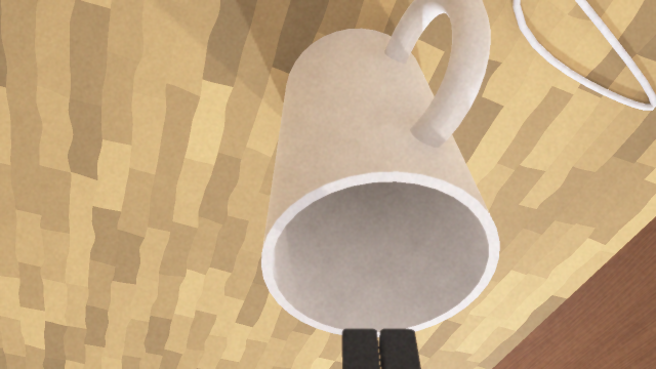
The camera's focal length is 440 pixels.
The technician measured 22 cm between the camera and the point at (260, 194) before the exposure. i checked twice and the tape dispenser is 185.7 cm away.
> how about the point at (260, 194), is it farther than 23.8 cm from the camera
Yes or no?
no
